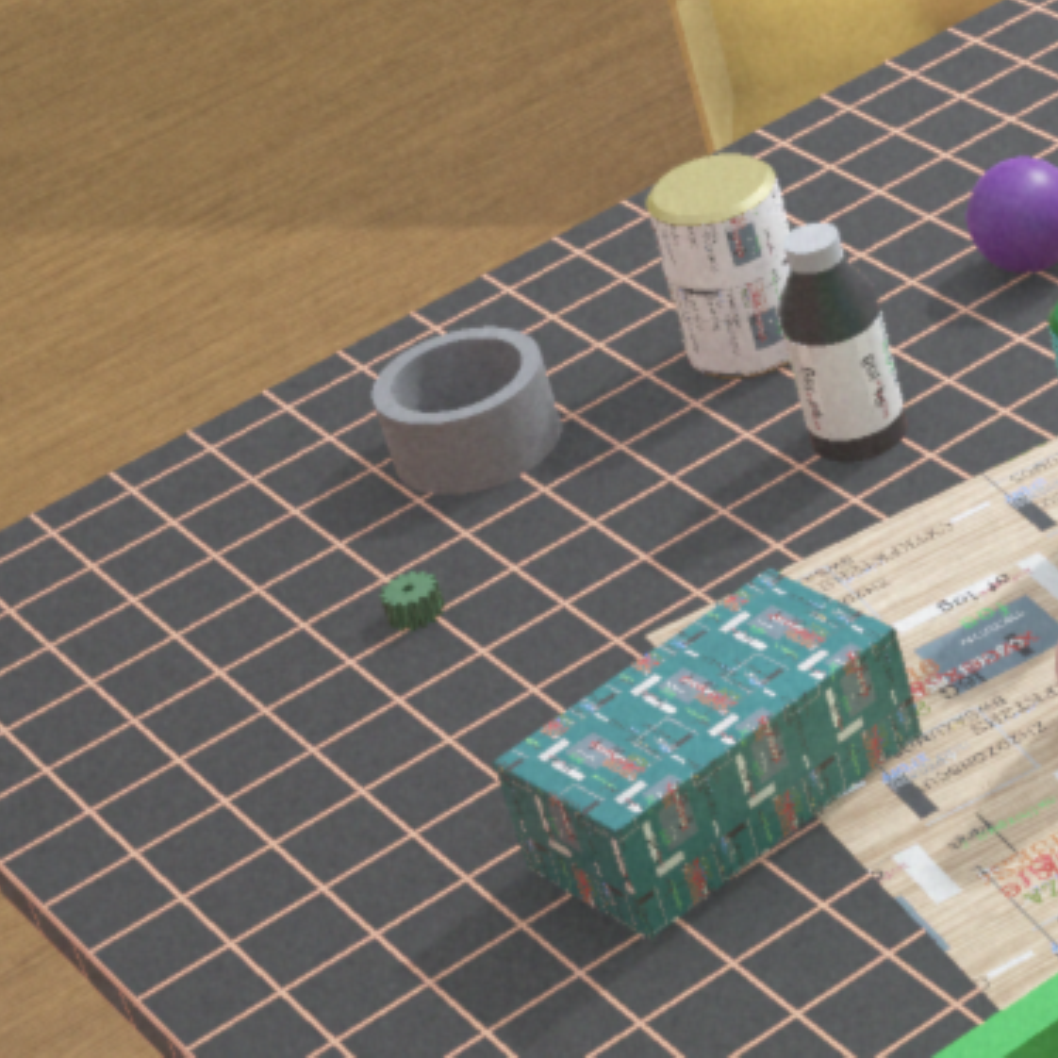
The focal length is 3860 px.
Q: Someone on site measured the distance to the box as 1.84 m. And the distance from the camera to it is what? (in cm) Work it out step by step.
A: Depth ≈ 184.0 cm (from the question)
So the depth is 184.0 cm.
